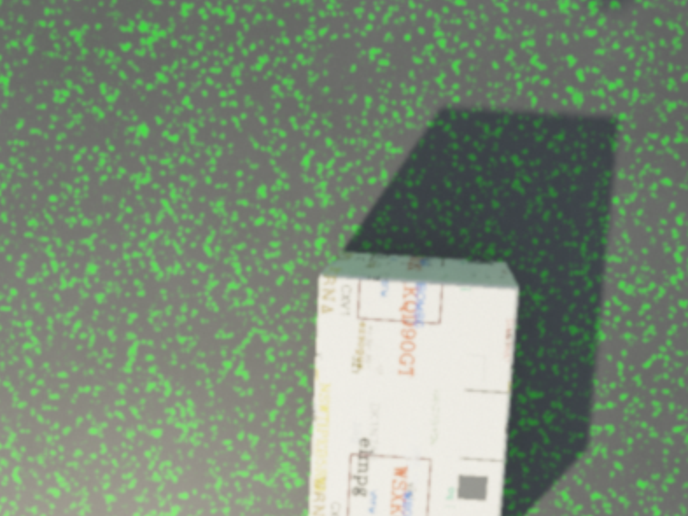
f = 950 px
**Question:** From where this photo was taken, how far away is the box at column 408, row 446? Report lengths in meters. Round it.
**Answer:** 0.23 metres.

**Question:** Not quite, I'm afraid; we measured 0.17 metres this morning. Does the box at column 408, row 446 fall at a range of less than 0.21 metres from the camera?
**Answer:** Yes.

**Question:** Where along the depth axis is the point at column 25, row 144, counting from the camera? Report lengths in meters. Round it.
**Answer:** 0.21 metres.

